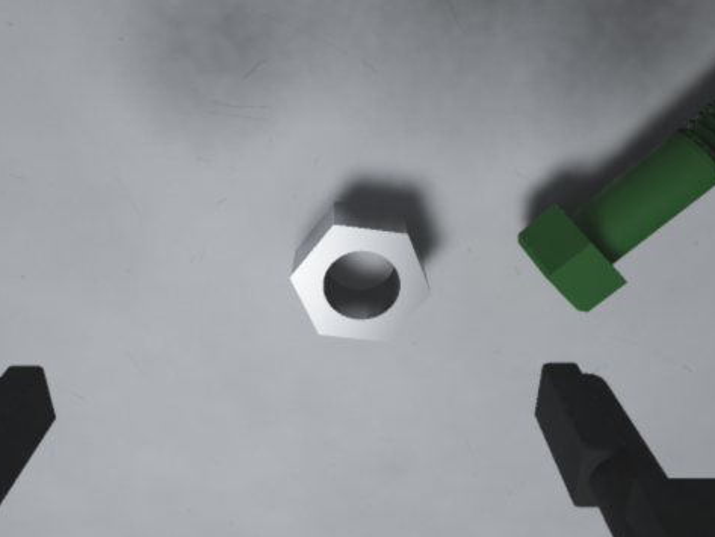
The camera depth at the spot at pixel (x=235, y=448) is 24.7 centimetres.
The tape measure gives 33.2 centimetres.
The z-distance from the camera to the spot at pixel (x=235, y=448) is 33.2 centimetres.
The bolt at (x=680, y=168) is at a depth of 23.4 centimetres.
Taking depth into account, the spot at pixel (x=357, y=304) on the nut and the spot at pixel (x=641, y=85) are 14.8 centimetres apart.
